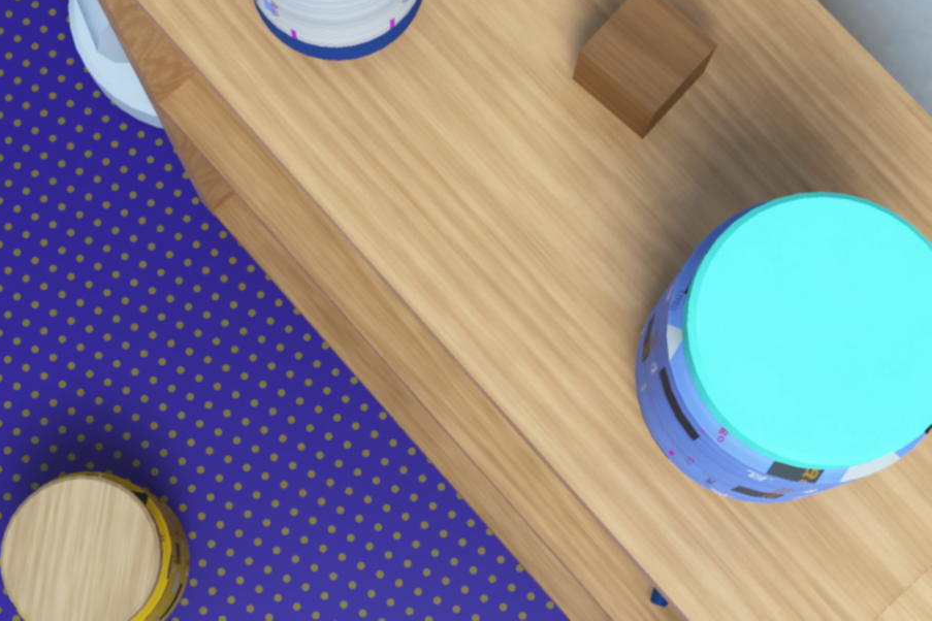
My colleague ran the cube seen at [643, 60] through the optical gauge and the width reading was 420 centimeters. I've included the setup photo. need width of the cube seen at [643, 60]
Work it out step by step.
420 centimeters can't be right, so I'll go by the picture.
Distance ≈ 58.8 cm
Edges: (603, 25), (683, 94)
Size in pixels = √((683 − 603)² + (94 − 25)²) = 106 px
Focal length ≈ 1850 px
Actual size = distance × size in pixels / focal length = 58.8 × 106 / 1850 = 3.4 cm
